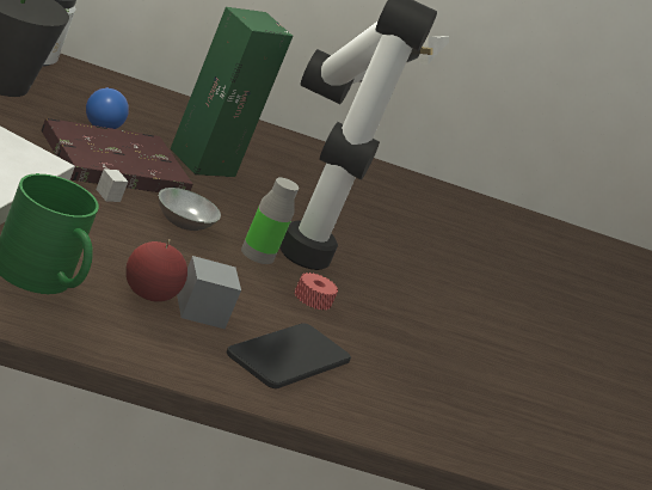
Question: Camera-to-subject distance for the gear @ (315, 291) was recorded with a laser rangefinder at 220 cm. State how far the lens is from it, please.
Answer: You said it's 220 cm.

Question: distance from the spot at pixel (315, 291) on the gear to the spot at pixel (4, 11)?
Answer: It comes to 56 cm.

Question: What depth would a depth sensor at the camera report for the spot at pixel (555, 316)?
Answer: The camera is 247 cm from the spot at pixel (555, 316).

